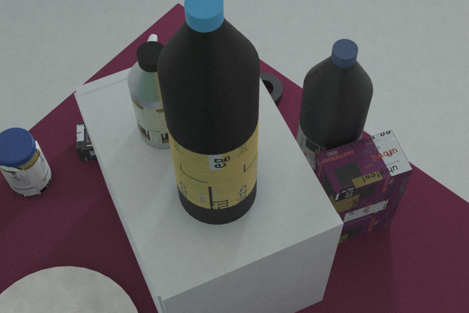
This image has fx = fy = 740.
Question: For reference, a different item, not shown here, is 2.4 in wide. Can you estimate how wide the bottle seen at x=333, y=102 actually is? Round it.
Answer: 3 in, roughly.

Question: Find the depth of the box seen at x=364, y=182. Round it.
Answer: Looks like 37 in.

